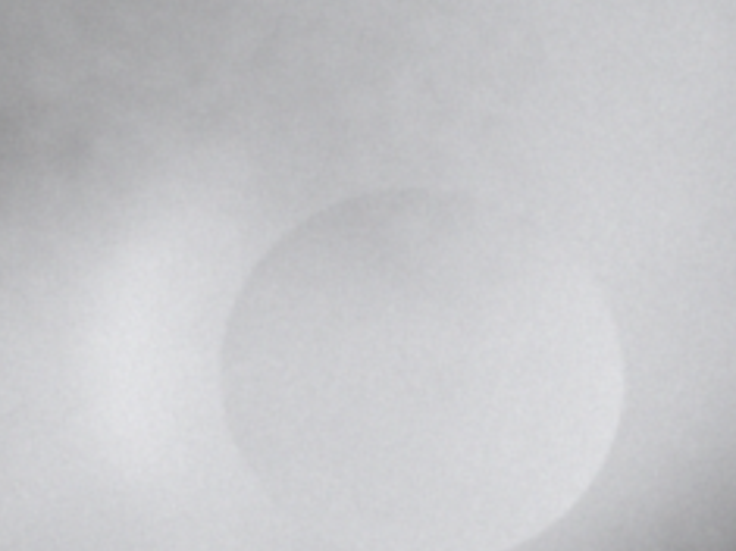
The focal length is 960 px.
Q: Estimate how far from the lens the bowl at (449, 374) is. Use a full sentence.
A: The range from the camera to the bowl at (449, 374) is 186 mm.
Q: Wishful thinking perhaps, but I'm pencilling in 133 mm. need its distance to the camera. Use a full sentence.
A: The distance from the camera to the bowl at (449, 374) is 186 mm.
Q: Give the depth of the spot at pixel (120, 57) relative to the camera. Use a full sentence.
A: The camera is separated from the spot at pixel (120, 57) by 157 mm.
